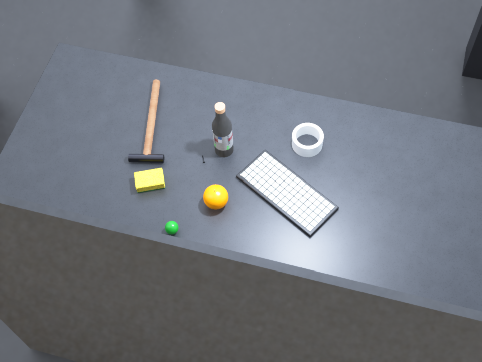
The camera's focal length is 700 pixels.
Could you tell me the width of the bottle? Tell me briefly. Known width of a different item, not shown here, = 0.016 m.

0.06 m or so.

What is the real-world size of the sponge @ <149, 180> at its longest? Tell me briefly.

Approximately 0.09 m.

